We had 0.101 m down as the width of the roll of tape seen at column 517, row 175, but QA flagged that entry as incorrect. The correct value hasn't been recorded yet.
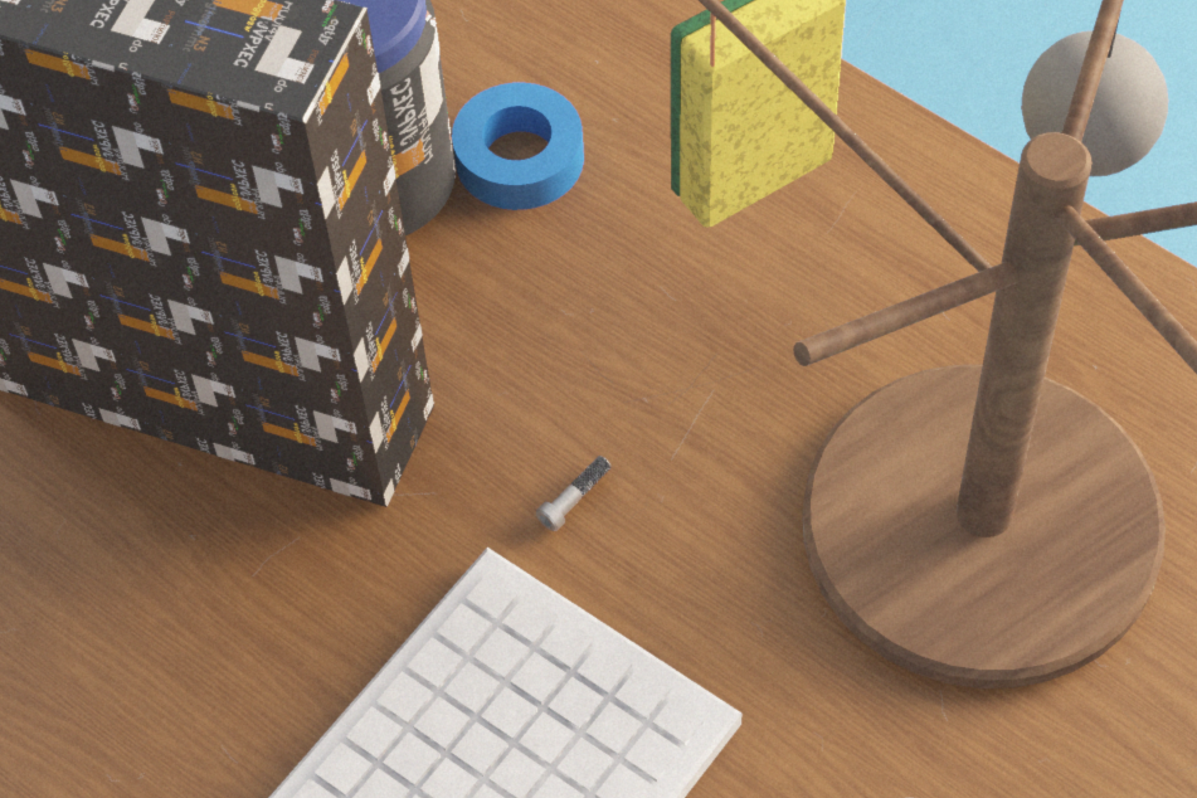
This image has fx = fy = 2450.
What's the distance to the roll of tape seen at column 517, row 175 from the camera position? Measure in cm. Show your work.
Actual size ~ 5.9 cm
Opposite edges: (453, 146), (582, 146)
Apparent size = 582 - 453 = 129 px
Distance from the camera = focal length * actual size / apparent size = 2450 * 5.9 / 129 = 112.1 cm
